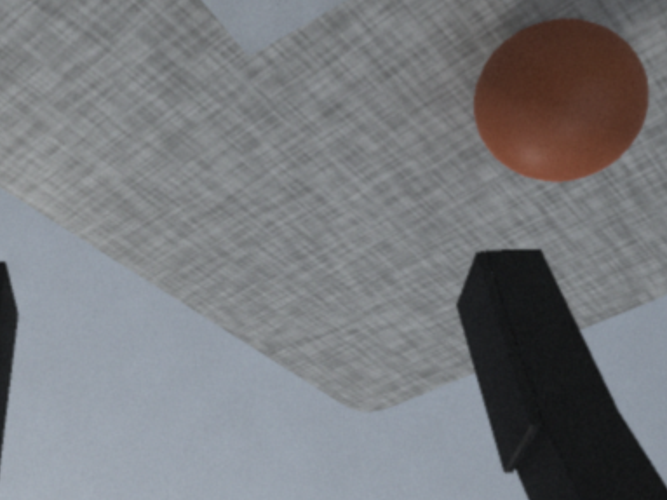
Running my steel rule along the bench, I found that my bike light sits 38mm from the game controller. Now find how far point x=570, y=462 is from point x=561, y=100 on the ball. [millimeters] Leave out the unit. 134
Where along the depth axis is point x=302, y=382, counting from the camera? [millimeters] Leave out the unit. 390
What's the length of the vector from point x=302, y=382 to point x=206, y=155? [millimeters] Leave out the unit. 146
